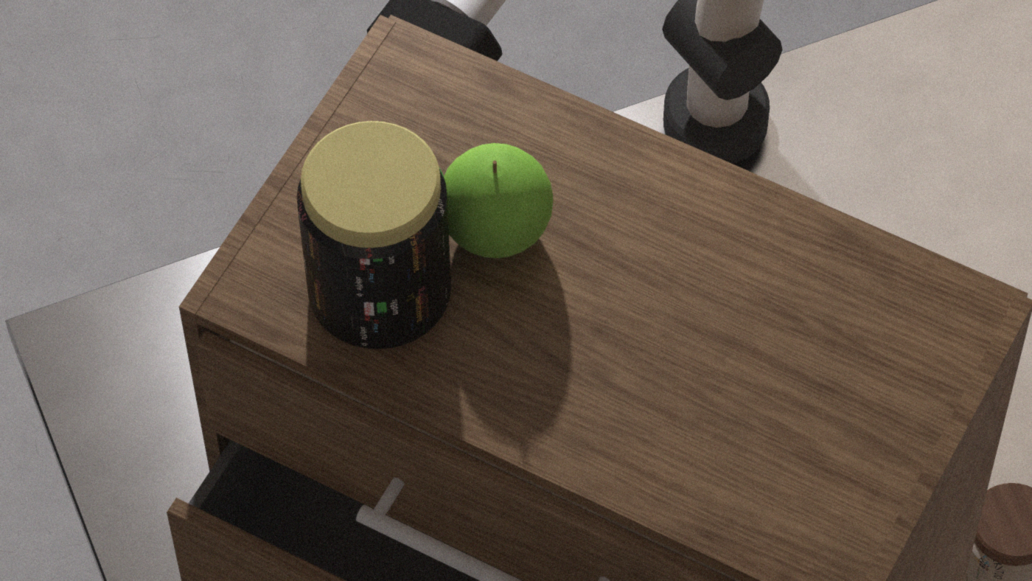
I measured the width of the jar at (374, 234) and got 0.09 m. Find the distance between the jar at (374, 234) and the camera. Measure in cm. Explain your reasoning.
Real size ≈ 9.0 cm (given)
Opposite edges: (301, 243), (448, 226)
Size in pixels = √((448 − 301)² + (243 − 226)²) = 148 px
Focal length ≈ 3230 px
Distance = focal length × real size / size in pixels = 3230 × 9.0 / 148 = 196.4 cm
